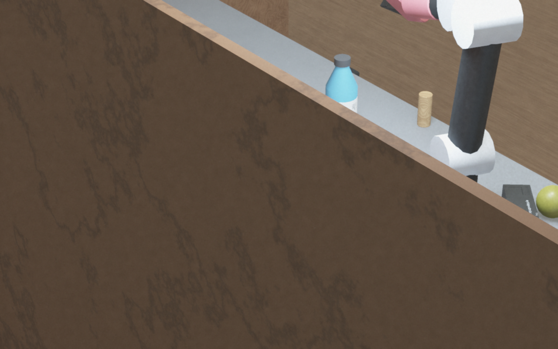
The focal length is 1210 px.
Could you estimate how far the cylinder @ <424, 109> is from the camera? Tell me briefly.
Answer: I'd say 2.32 meters.
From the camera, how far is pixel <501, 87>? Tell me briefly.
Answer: Close to 4.48 meters.
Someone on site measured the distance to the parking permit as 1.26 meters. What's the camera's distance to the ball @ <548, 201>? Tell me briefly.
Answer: About 2.04 meters.
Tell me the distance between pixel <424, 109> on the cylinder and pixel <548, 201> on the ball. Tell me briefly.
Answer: Estimated: 0.38 meters.
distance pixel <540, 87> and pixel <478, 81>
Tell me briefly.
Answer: They're about 2.68 meters apart.
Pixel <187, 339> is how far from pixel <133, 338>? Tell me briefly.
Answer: Approximately 0.21 meters.
